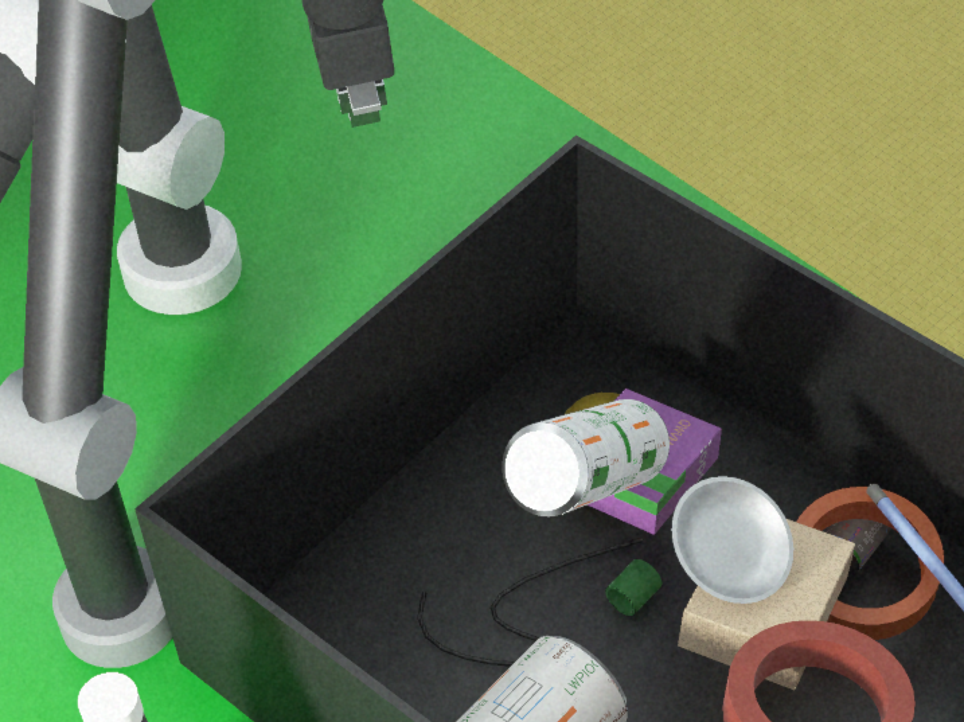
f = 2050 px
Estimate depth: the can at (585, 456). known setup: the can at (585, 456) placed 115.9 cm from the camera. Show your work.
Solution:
Depth = 115.9 cm (as stated)
So the depth is 115.9 cm.
